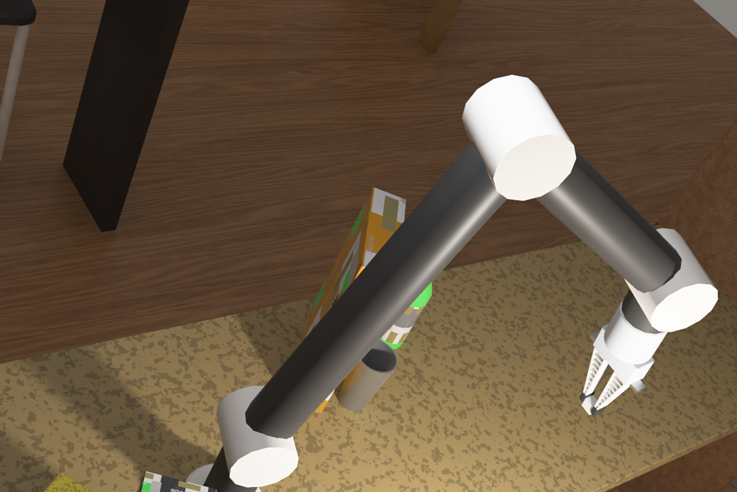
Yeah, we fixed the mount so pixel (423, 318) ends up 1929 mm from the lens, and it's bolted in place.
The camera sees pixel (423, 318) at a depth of 1929 mm.
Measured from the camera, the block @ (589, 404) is 1527 mm away.
